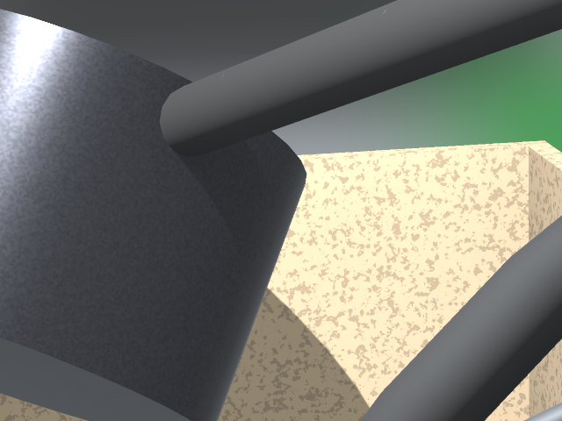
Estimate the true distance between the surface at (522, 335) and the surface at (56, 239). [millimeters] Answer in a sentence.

Going straight from the surface at (522, 335) to the surface at (56, 239) covers 342 mm.

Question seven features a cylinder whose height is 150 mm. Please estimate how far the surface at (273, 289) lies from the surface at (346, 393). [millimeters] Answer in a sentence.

A string stretched from the surface at (273, 289) to the surface at (346, 393) would measure 54 mm.

